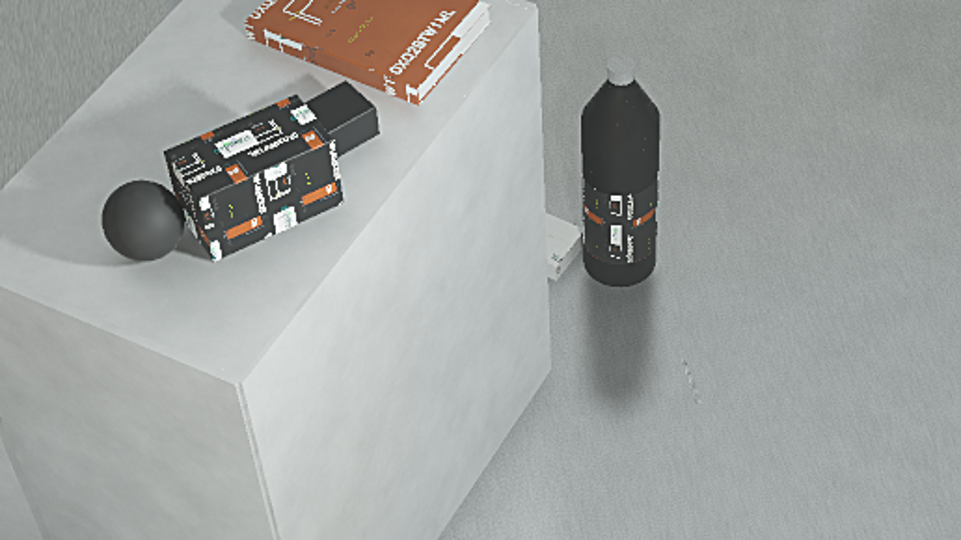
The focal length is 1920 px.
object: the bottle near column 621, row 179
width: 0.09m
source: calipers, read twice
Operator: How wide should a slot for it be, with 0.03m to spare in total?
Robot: 0.12m
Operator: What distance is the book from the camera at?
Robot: 1.82m
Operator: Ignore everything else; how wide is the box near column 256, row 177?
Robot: 0.14m
